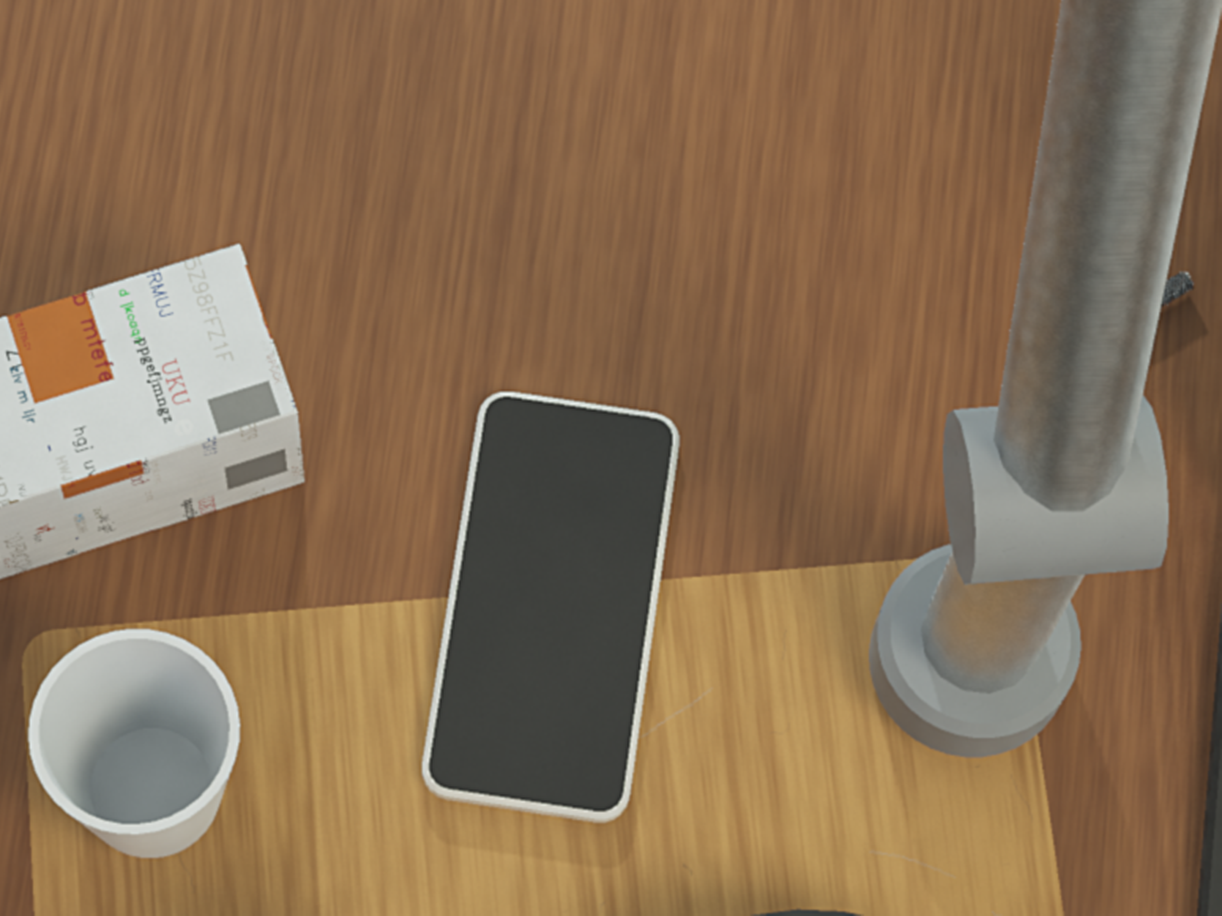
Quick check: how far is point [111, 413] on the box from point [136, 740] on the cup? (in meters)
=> approx. 0.12 m
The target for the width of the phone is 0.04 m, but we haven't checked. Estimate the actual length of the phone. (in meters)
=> approx. 0.15 m
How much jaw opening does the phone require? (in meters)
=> approx. 0.07 m
